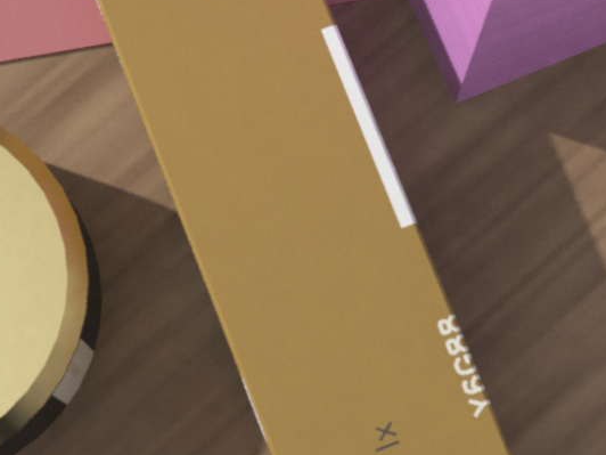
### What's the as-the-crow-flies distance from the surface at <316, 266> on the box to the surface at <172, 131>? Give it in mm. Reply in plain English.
Roughly 43 mm in a straight line.

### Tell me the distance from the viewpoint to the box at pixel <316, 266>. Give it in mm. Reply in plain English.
The depth is 358 mm.

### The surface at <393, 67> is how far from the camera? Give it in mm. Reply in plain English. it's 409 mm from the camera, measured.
The depth is 409 mm.

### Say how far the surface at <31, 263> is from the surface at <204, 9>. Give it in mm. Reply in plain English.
68 mm

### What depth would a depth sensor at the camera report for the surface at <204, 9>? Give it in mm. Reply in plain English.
370 mm from the camera.

